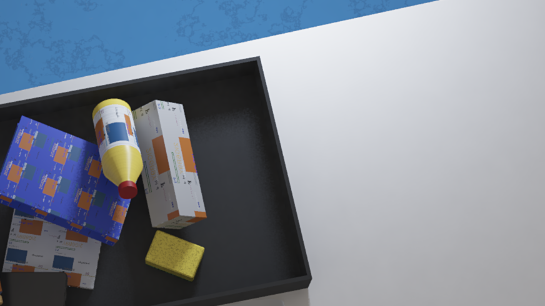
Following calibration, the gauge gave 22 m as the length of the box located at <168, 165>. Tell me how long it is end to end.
Roughly 22 centimeters. The 22 m figure must have the wrong number or unit.

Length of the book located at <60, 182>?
Approx. 22 centimeters

